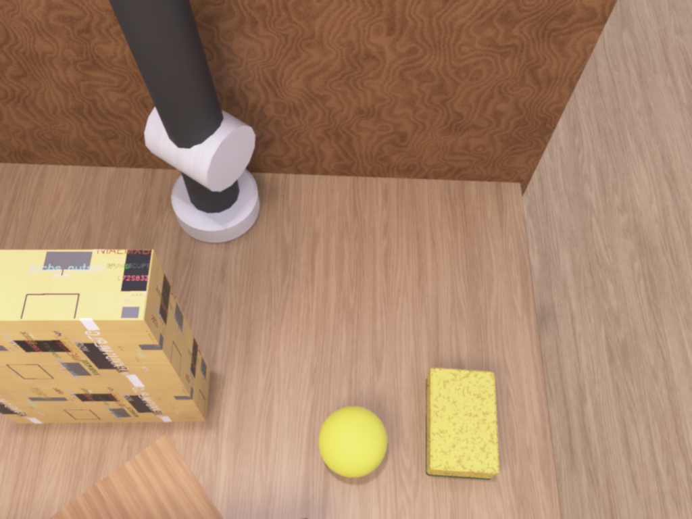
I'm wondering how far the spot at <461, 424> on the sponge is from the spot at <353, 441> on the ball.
11.5cm
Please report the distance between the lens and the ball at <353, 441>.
60.4cm
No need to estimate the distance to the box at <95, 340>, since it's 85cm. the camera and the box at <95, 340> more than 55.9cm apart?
Yes
